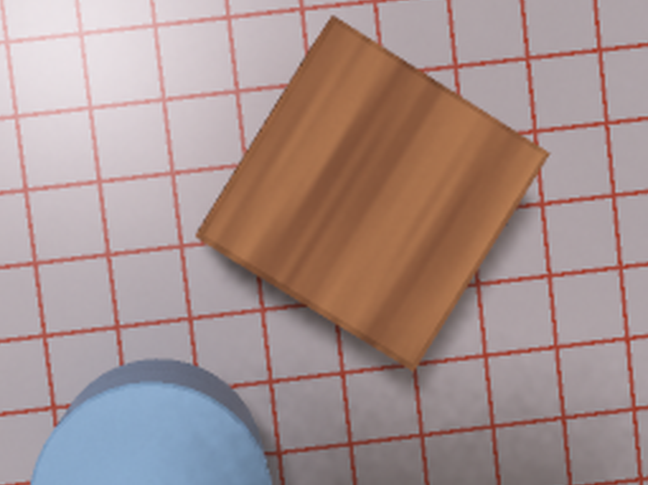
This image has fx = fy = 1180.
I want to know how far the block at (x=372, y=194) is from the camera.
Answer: 23.5cm.
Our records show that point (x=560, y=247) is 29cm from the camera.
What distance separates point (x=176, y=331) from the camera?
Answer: 28.1cm.
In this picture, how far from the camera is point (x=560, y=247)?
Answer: 29cm.
